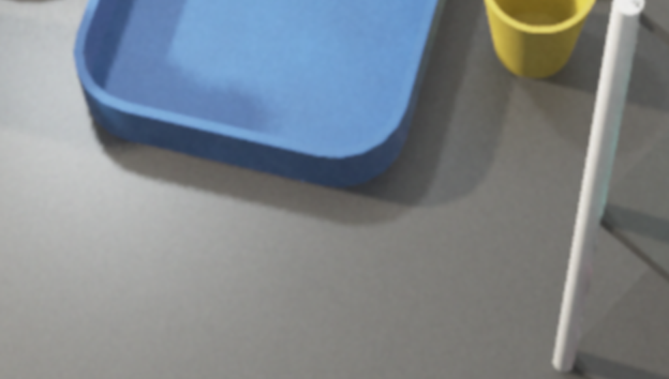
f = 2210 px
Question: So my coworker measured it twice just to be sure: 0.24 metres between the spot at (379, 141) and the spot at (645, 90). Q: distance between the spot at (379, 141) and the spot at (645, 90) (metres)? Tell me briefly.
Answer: The straight-line distance between the spot at (379, 141) and the spot at (645, 90) is 0.24 metres.

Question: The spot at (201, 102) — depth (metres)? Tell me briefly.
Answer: Measured from the camera, the spot at (201, 102) is 1.84 metres away.

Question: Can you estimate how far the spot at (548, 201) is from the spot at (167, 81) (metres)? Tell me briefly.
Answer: The distance from the spot at (167, 81) to the spot at (548, 201) is 0.33 metres.

